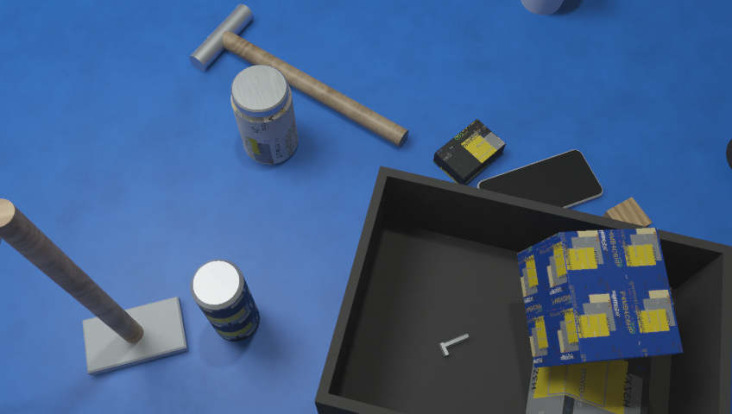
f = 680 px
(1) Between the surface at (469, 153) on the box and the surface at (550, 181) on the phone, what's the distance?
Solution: 11 cm
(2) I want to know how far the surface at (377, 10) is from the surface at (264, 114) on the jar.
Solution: 31.3 cm
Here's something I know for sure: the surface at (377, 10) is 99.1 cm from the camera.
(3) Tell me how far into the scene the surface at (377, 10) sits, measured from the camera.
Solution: 99.1 cm
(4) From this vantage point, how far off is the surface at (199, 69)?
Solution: 94 cm
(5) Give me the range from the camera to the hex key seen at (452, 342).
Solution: 77.2 cm
